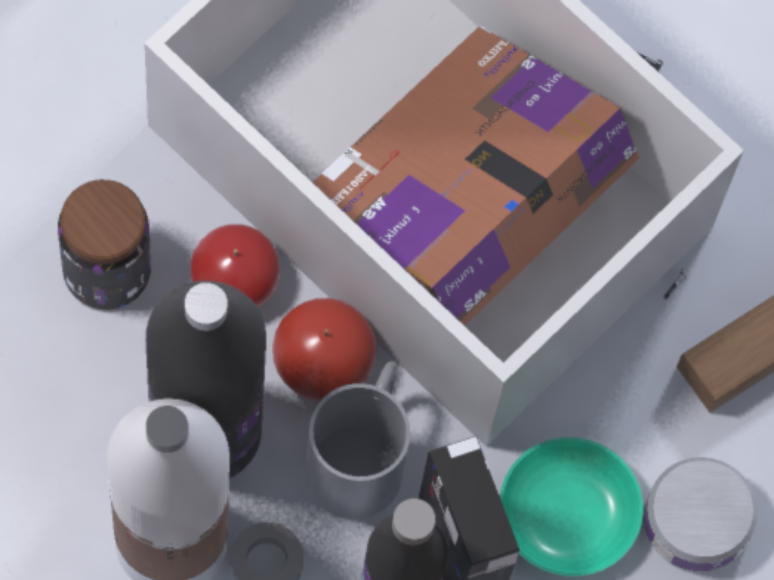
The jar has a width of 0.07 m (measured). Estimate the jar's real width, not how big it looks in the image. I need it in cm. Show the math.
Physical size = 7.0 cm (your figure)
No estimate is needed, so the answer is 7.0 cm.
